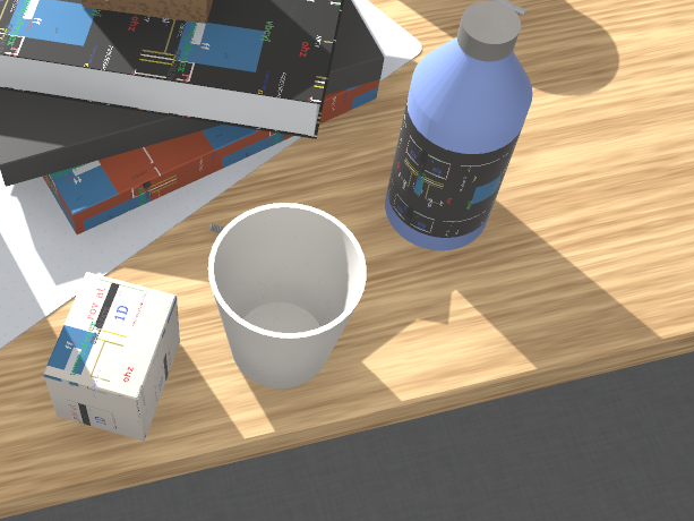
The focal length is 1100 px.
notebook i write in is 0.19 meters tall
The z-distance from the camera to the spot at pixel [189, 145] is 0.697 meters.
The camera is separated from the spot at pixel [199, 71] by 0.655 meters.
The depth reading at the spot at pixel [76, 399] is 0.588 meters.
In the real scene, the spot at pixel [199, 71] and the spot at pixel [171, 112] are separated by 0.037 meters, point to point.
